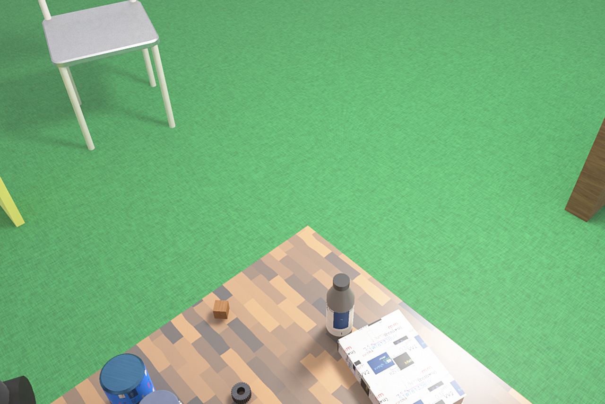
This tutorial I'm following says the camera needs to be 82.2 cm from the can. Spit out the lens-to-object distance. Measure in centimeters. 93.6
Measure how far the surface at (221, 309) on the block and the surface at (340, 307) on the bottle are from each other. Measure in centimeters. 25
